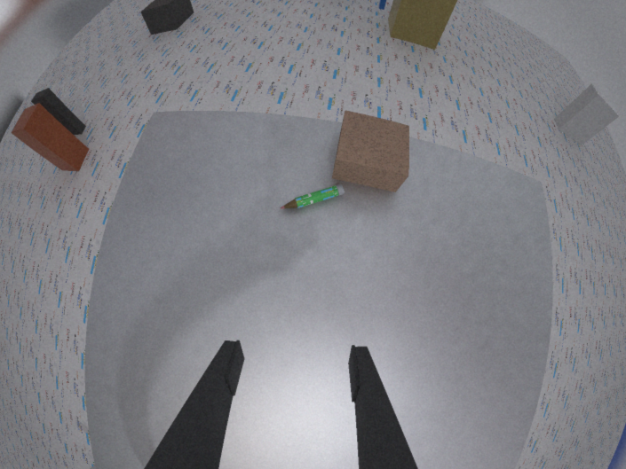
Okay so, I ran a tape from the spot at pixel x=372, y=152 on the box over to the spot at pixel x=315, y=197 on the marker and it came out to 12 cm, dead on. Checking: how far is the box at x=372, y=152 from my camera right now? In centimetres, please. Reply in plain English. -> 38.5 cm from the camera.
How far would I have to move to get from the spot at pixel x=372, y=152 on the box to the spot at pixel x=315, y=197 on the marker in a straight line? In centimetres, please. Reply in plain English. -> 12 cm
